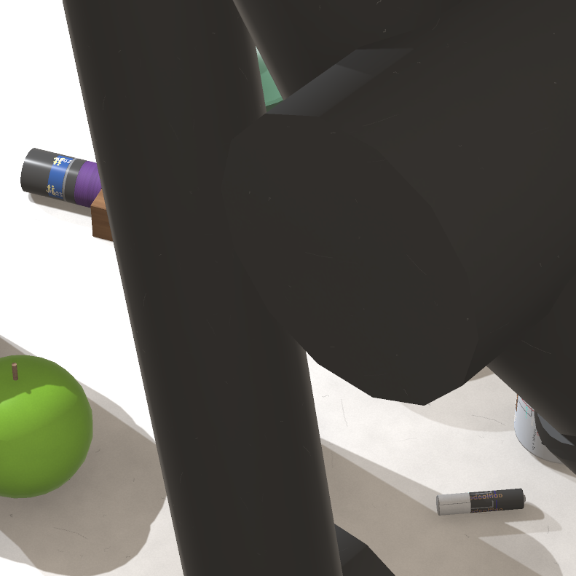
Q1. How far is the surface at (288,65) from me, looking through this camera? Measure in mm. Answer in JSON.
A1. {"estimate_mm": 669}

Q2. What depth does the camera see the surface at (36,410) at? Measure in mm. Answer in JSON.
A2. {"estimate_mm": 1349}

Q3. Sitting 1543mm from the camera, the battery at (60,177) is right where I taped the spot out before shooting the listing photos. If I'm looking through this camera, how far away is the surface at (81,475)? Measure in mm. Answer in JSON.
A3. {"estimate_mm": 1403}

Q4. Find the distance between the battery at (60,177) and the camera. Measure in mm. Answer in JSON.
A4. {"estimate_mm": 1543}

